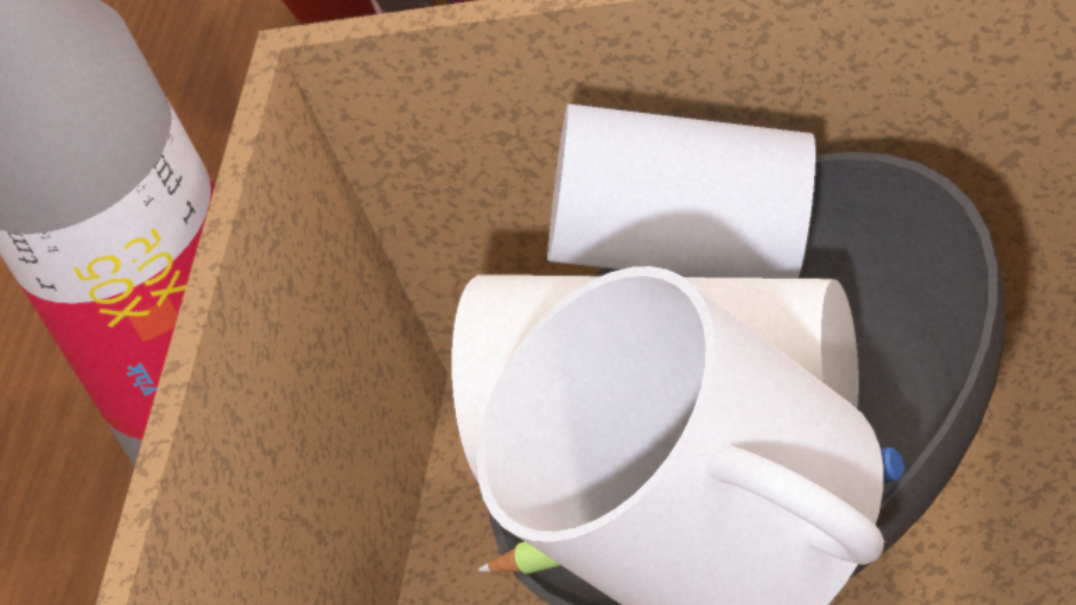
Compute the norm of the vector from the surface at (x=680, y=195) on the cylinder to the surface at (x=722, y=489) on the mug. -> 16 cm
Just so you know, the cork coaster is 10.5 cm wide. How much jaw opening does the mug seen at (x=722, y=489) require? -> 11.3 cm
